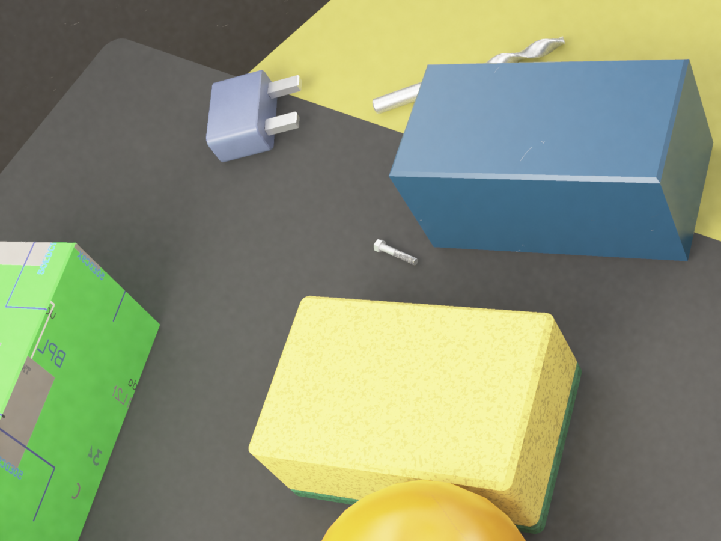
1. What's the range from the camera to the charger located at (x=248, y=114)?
57.1cm
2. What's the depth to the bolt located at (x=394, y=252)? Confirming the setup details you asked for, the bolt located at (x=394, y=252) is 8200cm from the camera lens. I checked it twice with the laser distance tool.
It looks closer to 51.5cm, so I'd double-check that 8200cm.
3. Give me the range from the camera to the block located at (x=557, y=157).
44.5cm
